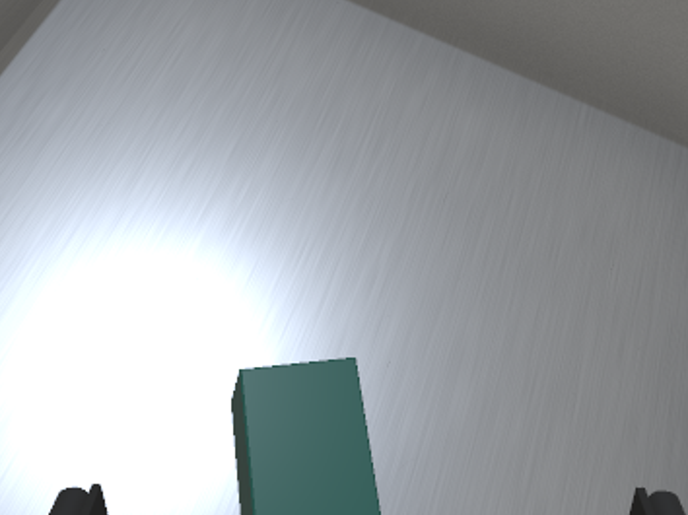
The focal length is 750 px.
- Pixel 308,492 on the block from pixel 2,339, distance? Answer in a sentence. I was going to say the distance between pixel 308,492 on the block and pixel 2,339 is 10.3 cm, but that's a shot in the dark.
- The direct distance between pixel 308,492 on the block and pixel 2,339 works out to 8.9 cm.
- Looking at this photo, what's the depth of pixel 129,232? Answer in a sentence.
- The scene depth at pixel 129,232 is 21.1 cm.
